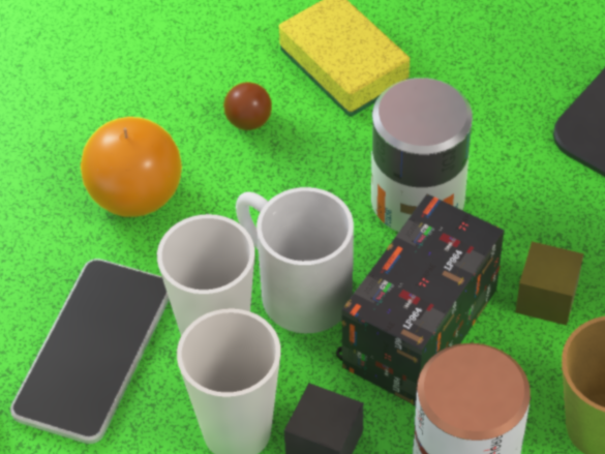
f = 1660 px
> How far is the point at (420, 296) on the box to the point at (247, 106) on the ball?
25.6 cm
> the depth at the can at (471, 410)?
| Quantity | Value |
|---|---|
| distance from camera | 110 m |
About 107.9 cm, going by the photo. Is 110 m a typo?
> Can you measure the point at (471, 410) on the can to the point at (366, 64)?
38.6 cm
